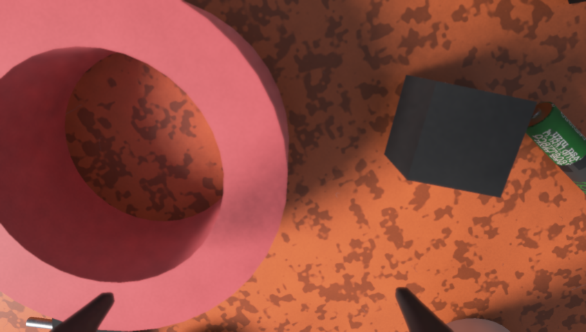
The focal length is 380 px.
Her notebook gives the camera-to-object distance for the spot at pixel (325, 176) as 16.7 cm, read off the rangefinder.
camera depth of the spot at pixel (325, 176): 16.7 cm.
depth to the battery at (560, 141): 14.8 cm.
